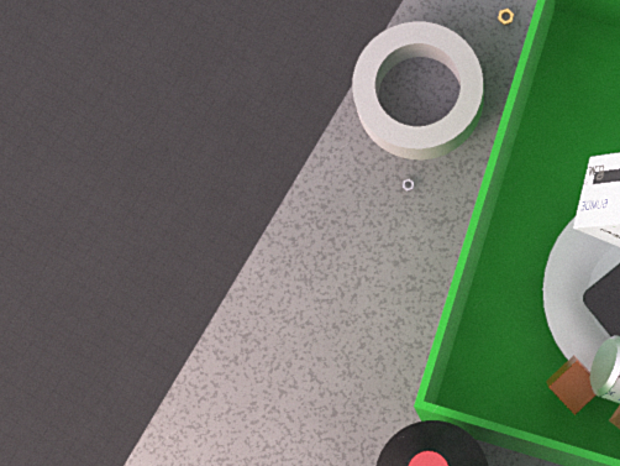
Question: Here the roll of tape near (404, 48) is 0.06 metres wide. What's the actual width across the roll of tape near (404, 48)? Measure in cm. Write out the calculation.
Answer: True size ~ 6.0 cm (as stated)
No estimate is needed, so the answer is 6.0 cm.
